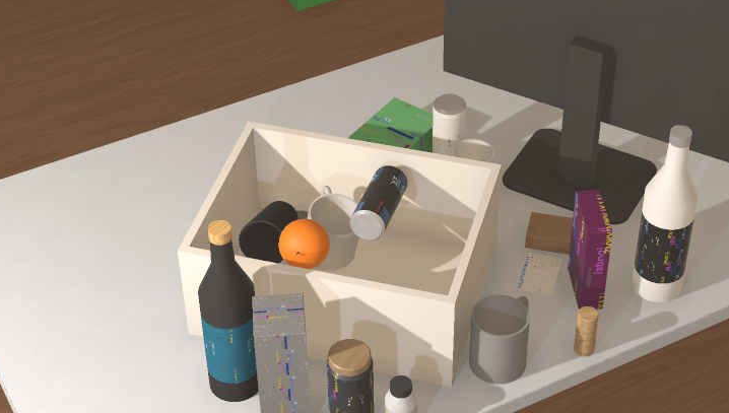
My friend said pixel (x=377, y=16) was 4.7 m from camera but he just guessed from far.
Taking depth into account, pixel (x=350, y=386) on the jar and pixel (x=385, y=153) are 0.42 m apart.
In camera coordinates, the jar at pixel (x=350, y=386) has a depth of 2.01 m.
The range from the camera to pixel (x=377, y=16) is 4.32 m.
